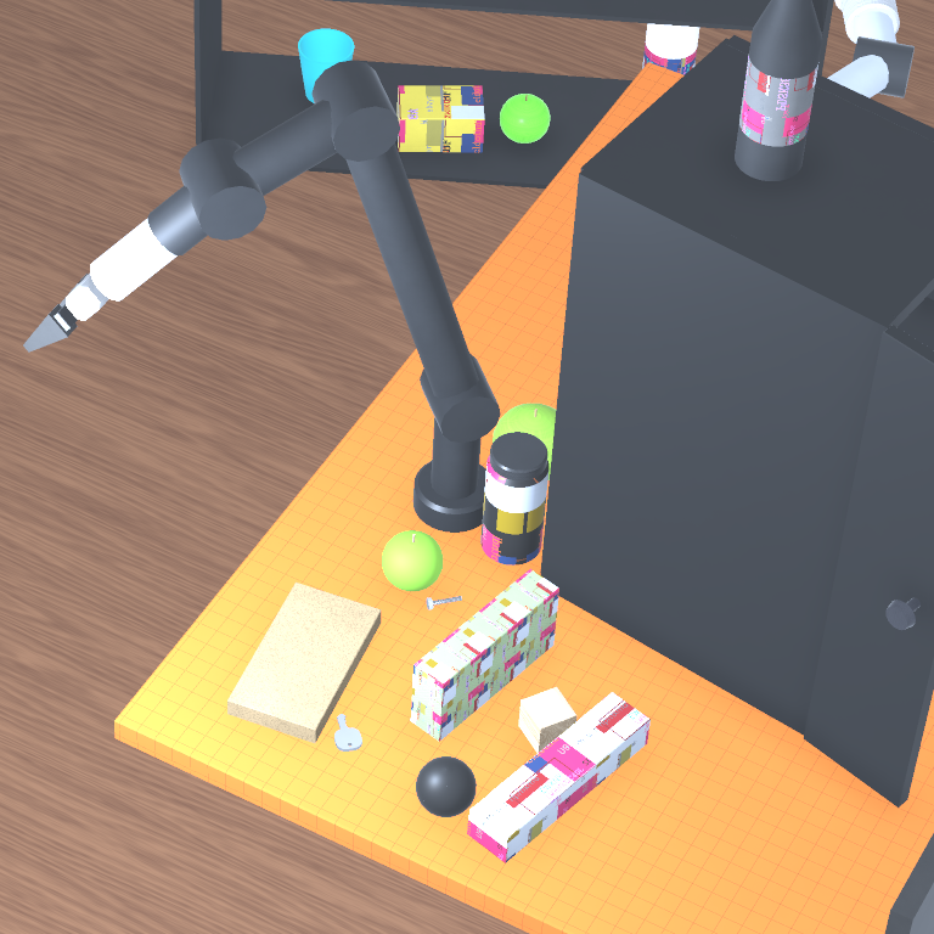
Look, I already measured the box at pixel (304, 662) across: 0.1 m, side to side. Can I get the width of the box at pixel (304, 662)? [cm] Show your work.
Actual size = 10.0 cm, as given
Answer: 10.0 cm
